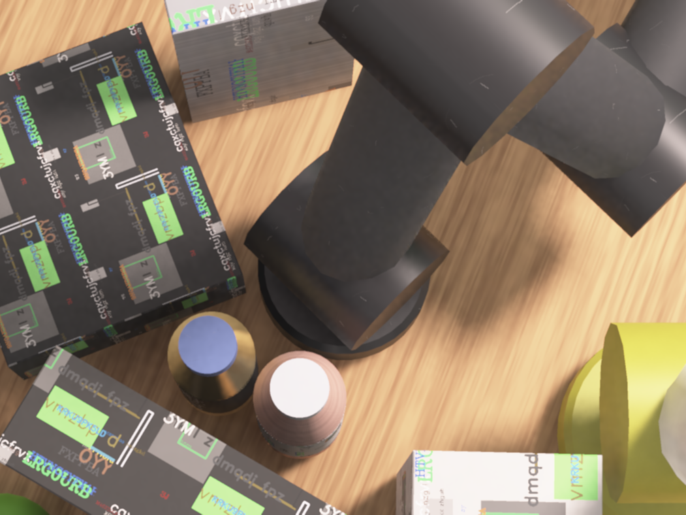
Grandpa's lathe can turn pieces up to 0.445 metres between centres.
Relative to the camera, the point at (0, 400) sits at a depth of 1.084 metres.
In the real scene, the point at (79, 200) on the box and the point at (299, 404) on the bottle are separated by 0.192 metres, point to point.
